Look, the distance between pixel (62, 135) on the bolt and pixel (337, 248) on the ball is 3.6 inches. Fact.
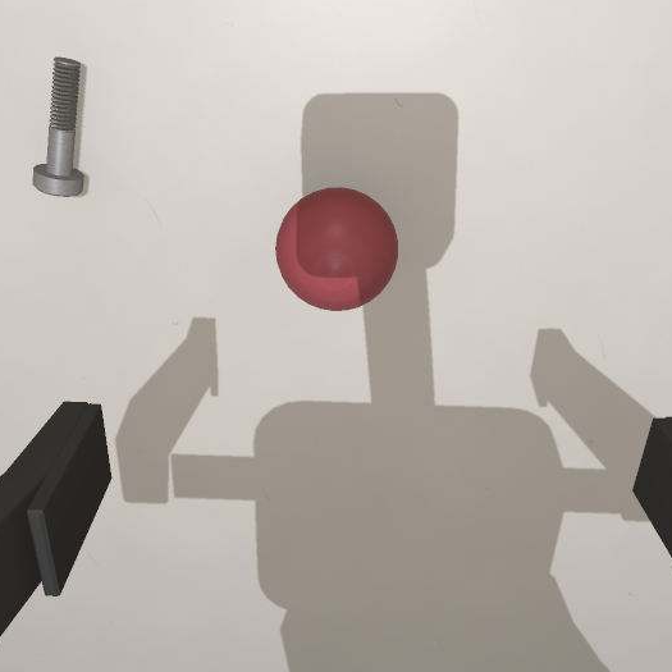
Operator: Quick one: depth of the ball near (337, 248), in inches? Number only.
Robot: 7.8
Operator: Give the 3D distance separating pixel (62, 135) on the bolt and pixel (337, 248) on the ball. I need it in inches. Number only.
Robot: 3.6
